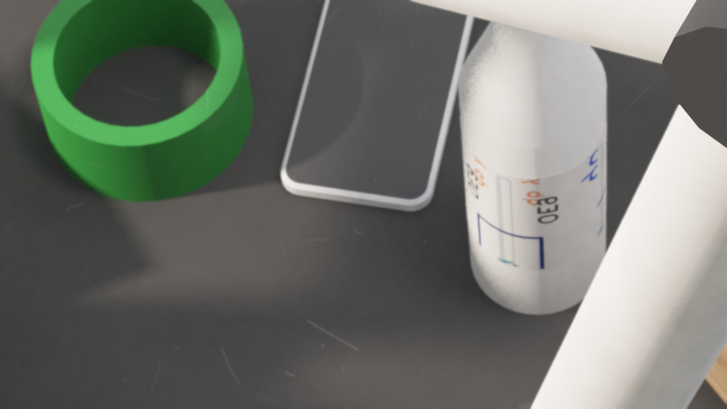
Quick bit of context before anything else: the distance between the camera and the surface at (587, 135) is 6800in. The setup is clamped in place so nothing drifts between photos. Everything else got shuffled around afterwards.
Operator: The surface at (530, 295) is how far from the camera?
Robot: approximately 51.7in
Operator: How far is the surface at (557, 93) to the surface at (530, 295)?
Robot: approximately 5.7in
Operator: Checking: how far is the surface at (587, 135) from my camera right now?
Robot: About 48in, going by the photo. Is 6800in a typo?
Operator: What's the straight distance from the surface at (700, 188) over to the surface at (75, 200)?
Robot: approximately 22.2in
